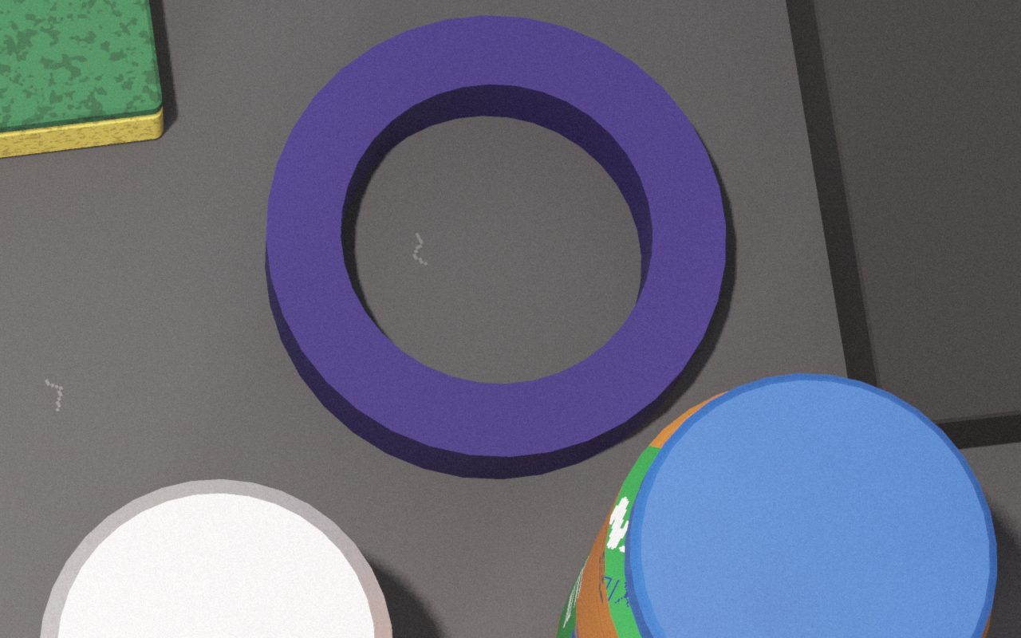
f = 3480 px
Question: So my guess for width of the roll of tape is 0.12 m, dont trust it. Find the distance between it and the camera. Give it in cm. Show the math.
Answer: True span: about 11.1 cm
Edge pixels: (266, 235), (724, 259)
Span in pixels = sqrt((724 - 266)^2 + (259 - 235)^2) = 459 px
Depth = focal length * true span / span in pixels = 3480 * 11.1 / 459 = 84.2 cm
